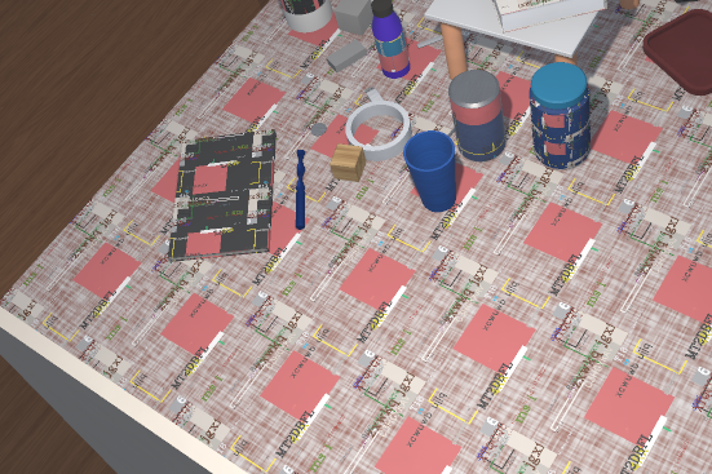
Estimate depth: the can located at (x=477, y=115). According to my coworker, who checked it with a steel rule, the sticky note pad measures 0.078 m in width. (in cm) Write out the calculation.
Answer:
Real span ≈ 6.3 cm
Edges: (453, 119), (502, 112)
Apparent span = √((502 − 453)² + (119 − 112)²) = 49 px
Focal length ≈ 1030 px
Depth = focal length × real span ÷ apparent span = 1030 × 6.3 ÷ 49 = 132.4 cm
